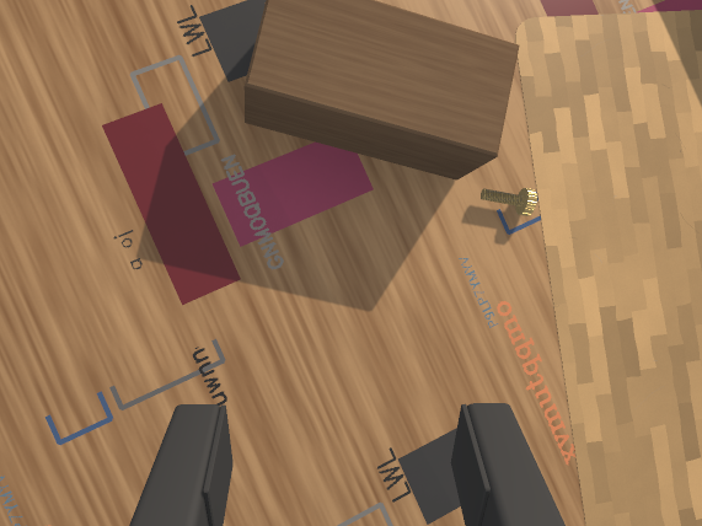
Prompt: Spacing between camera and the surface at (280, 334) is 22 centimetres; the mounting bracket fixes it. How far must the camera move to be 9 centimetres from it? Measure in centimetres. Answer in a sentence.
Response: That comes to 13 centimetres.

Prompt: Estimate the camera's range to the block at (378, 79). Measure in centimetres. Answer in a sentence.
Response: The depth is 19 centimetres.

